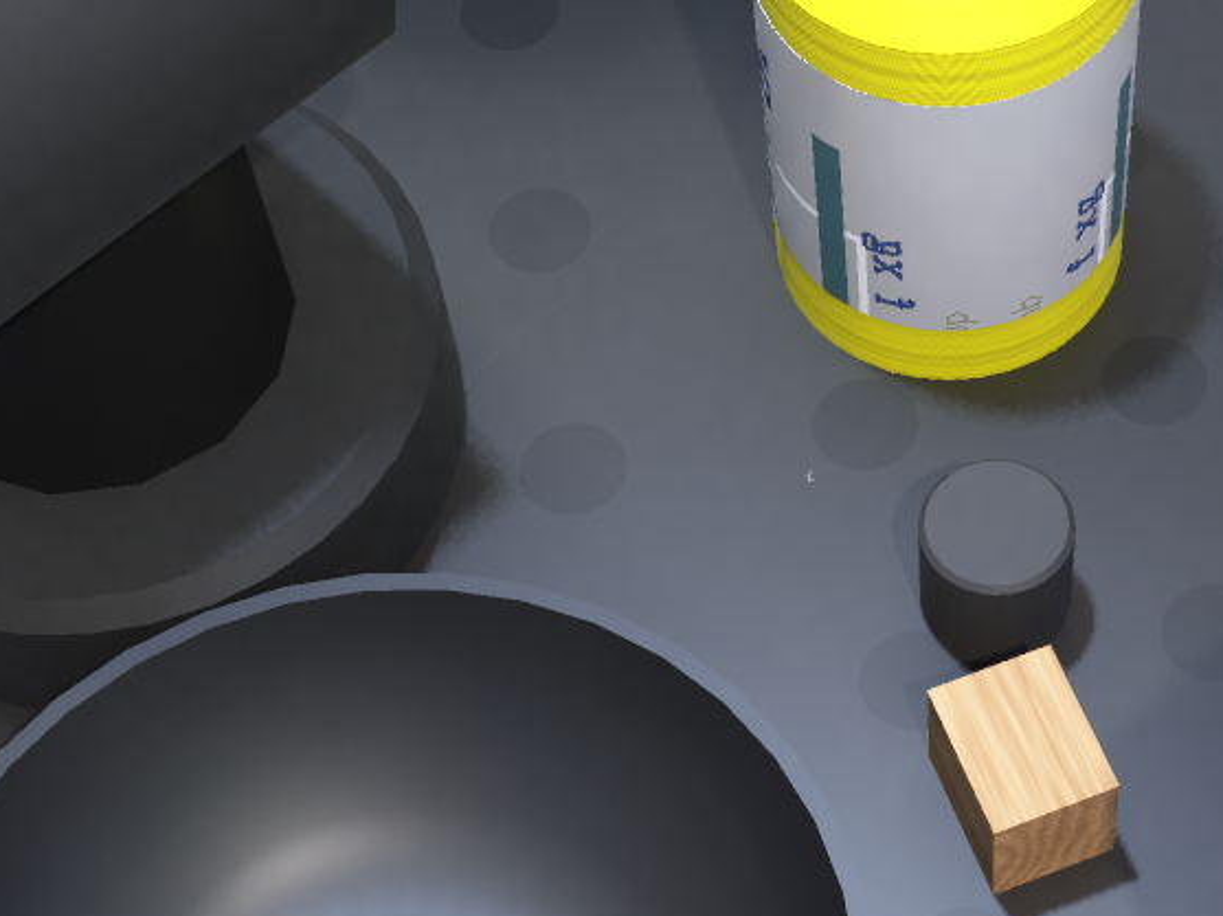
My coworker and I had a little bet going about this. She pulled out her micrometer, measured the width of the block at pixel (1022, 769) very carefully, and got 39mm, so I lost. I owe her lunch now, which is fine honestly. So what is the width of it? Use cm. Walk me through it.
True size = 3.9 cm (your figure)
Answer: 3.9 cm
